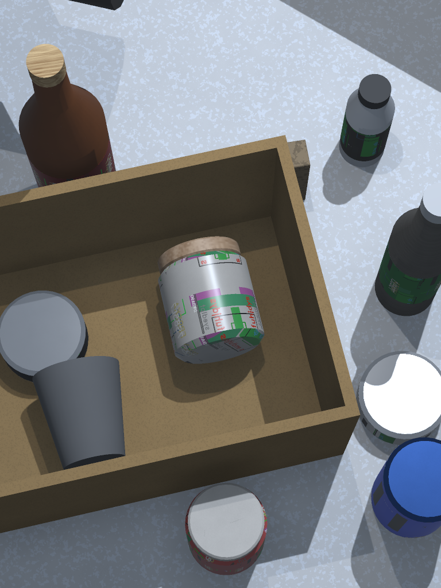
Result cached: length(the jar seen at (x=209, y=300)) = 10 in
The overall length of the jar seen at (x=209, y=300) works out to 10 in.
